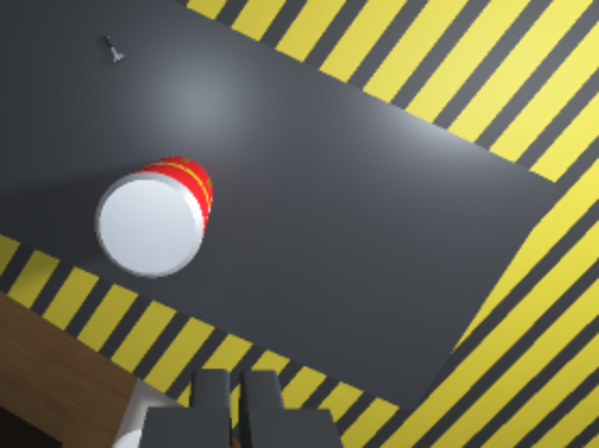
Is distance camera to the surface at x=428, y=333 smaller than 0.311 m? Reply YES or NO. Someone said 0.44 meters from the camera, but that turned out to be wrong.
NO
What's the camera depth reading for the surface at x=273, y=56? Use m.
The surface at x=273, y=56 sits about 0.323 m away.
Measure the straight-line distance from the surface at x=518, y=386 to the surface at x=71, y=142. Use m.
approx 0.481 m
